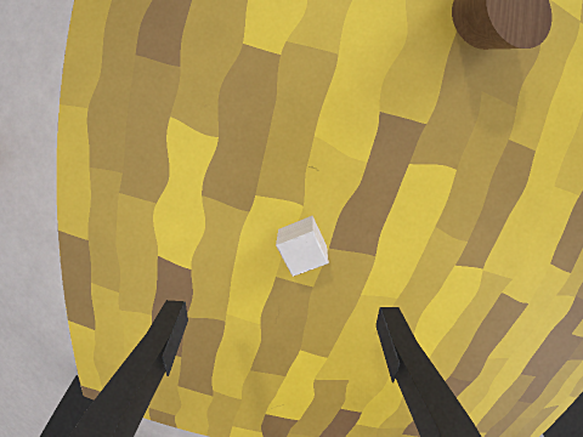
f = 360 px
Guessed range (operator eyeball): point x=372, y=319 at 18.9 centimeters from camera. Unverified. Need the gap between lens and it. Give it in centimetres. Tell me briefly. The camera depth at point x=372, y=319 is 24.9 centimeters.
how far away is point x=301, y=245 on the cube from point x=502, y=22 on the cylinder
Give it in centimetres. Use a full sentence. Point x=502, y=22 on the cylinder and point x=301, y=245 on the cube are 15.7 centimeters apart.
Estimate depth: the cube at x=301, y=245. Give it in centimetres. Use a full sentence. The camera is separated from the cube at x=301, y=245 by 20 centimeters.
